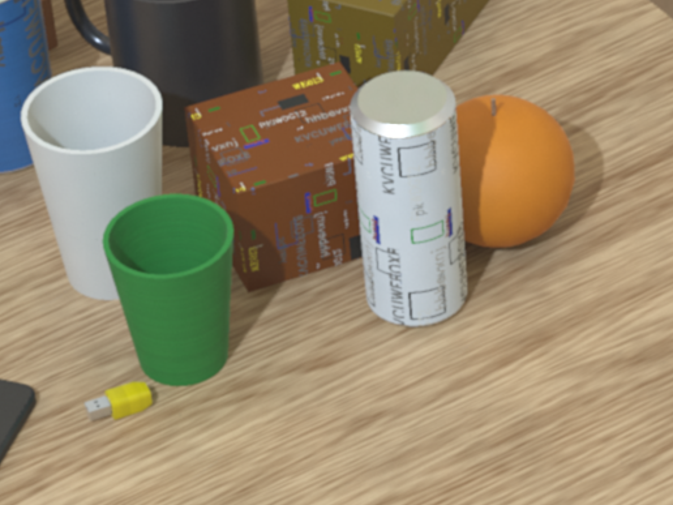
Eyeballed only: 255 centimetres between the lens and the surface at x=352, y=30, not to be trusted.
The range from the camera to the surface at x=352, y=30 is 194 centimetres.
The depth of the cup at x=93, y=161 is 179 centimetres.
